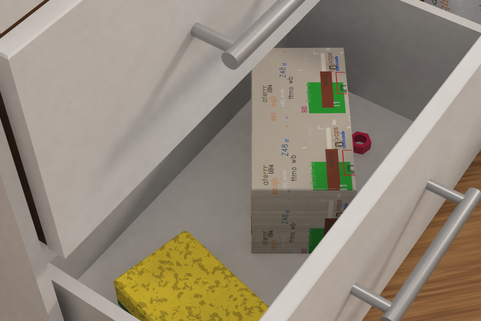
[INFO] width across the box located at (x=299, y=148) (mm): 71
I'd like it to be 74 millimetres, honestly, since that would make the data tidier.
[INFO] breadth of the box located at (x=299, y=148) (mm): 71
